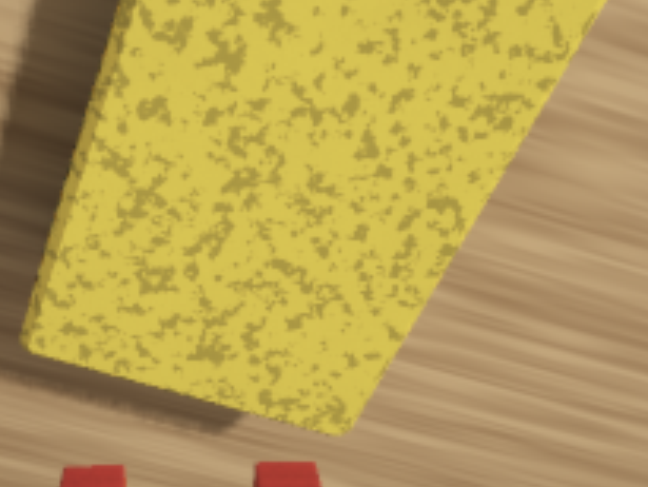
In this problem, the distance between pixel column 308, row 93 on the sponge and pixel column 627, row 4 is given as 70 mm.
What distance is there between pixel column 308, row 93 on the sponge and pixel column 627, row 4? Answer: It comes to 70 mm.
